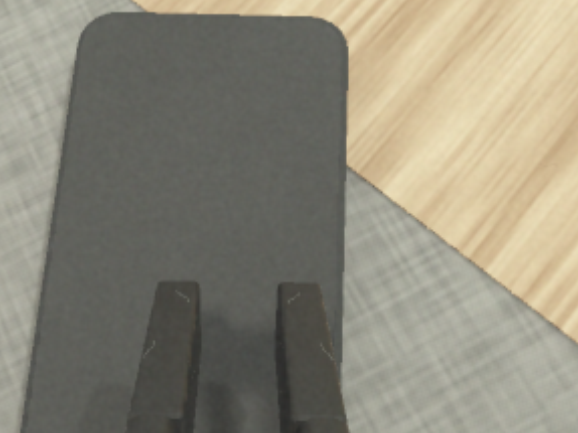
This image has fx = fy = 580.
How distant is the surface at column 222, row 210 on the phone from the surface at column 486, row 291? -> 65mm
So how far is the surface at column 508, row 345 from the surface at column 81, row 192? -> 106mm
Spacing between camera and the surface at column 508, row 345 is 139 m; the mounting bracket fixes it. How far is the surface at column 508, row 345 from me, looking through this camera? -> About 139mm, going by the photo. Is 139 m a typo?
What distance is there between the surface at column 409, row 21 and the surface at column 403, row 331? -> 81mm
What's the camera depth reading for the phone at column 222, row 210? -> 134mm
